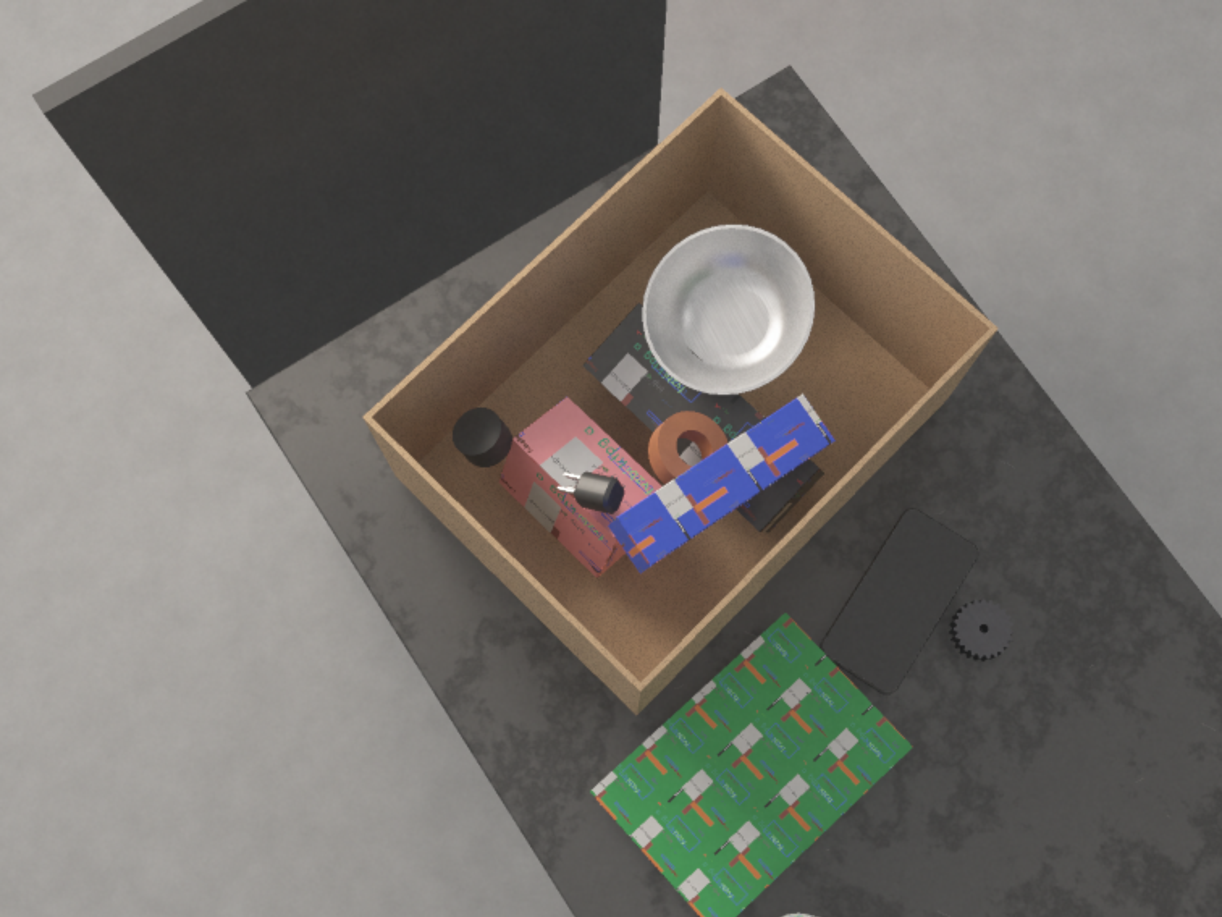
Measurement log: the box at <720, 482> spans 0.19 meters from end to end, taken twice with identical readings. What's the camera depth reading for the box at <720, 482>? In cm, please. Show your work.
Physical size ~ 19.0 cm (as stated)
Edges: (624, 547), (818, 418)
Size in the image = sqrt((818 - 624)**2 + (547 - 418)**2) = 233 px
Focal length ~ 1370 px
Depth = focal length * physical size / size in the image = 1370 * 19.0 / 233 = 111.7 cm
